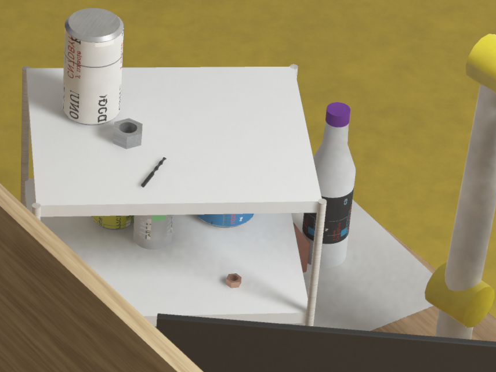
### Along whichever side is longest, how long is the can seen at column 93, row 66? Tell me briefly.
Looks like 0.13 m.

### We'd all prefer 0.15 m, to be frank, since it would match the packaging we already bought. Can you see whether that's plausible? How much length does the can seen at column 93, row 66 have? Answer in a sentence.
I'd put the can seen at column 93, row 66 at 0.13 m.

